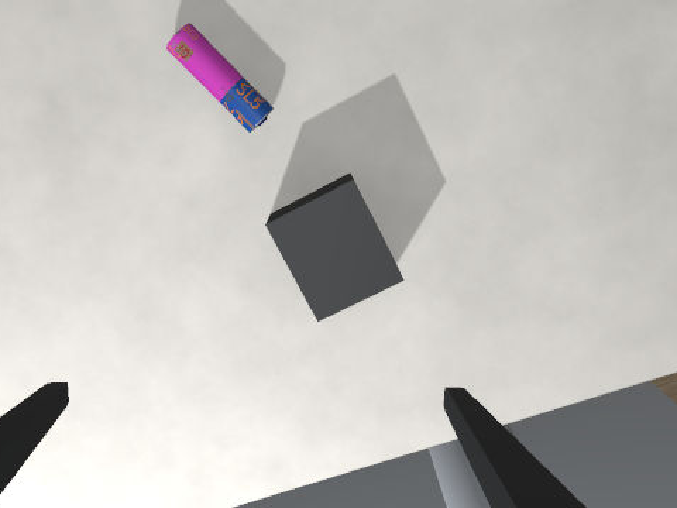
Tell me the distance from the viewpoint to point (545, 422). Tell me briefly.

Relative to the camera, point (545, 422) sits at a depth of 103.2cm.

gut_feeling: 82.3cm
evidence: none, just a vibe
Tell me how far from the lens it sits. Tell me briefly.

The camera sees point (545, 422) at a depth of 103.2cm.

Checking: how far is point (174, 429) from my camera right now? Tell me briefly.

The distance from the camera to point (174, 429) is 43.8cm.

